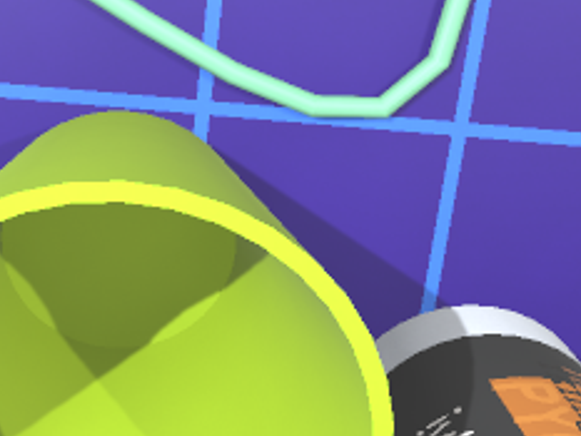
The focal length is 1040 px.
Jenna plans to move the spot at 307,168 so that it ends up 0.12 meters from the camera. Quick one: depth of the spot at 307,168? 0.234 meters.
